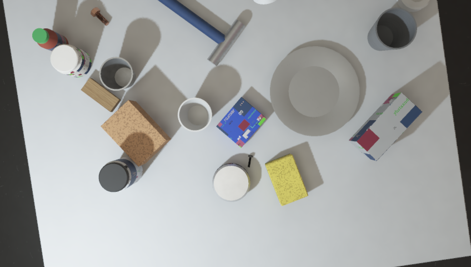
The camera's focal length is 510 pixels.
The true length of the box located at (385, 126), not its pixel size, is 5.9 in.
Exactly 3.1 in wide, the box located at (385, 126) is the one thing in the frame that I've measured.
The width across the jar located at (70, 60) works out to 2.4 in.
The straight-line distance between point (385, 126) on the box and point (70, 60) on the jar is 27 in.
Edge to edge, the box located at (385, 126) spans 3.1 in.
